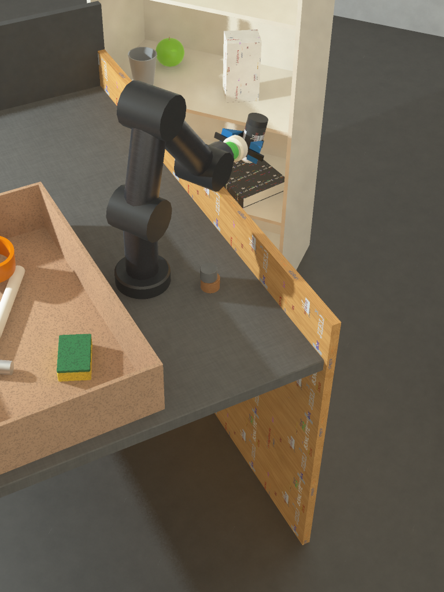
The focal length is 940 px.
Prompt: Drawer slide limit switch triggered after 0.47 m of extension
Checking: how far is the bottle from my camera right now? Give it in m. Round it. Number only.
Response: 2.1

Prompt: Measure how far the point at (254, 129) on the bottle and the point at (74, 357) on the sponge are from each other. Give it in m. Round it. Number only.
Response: 0.7

